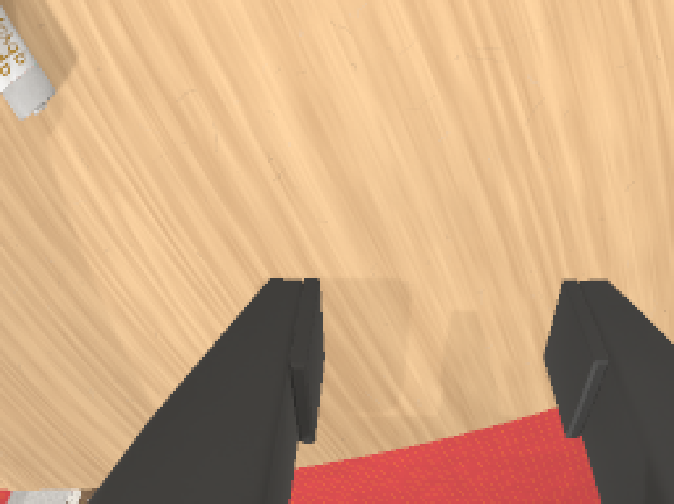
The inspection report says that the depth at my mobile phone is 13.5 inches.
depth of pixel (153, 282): 7.7 inches
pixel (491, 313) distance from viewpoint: 7.6 inches
